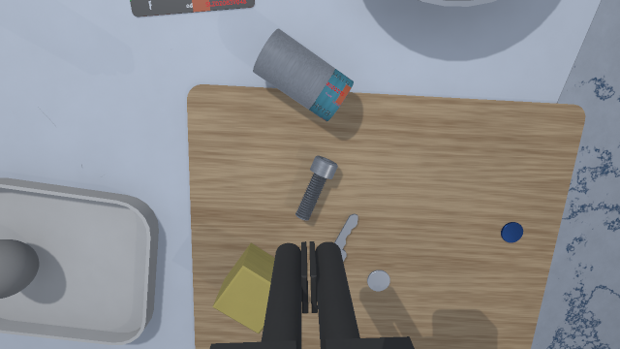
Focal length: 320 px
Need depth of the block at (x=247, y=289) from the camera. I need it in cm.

22.5 centimeters

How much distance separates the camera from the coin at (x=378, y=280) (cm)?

27 centimeters

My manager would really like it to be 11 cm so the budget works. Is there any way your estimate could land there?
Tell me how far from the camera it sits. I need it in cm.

27 centimeters

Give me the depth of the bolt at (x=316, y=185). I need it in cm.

23.7 centimeters

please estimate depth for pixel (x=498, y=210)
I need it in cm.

26.2 centimeters

